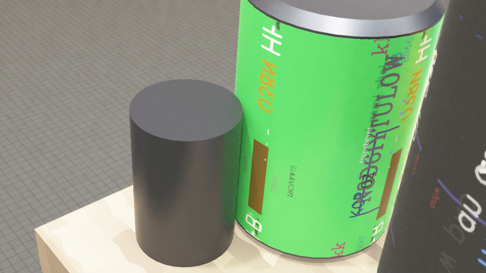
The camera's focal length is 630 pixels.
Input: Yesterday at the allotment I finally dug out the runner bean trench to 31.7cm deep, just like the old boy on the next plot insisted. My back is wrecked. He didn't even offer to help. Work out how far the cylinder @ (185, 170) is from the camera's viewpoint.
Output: 22.9cm.
